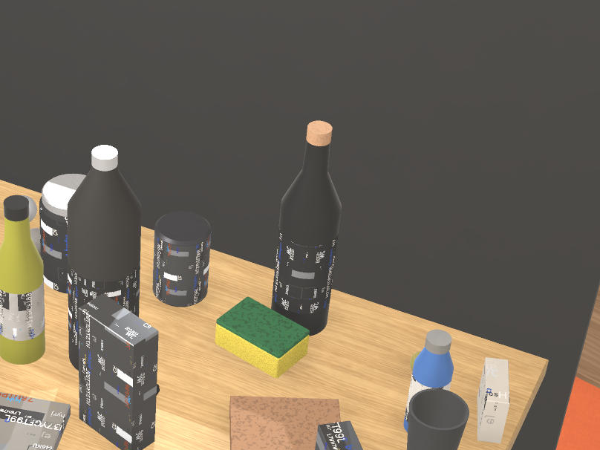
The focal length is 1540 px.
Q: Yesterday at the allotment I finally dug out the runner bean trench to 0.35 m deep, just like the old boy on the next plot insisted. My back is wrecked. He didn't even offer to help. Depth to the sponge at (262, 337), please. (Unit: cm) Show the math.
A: Actual size ≈ 11.3 cm
Endpoints: (223, 315), (300, 358)
Apparent size = sqrt((300 - 223)^2 + (358 - 315)^2) = 88 px
Distance = focal length * actual size / apparent size = 1540 * 11.3 / 88 = 197.8 cm
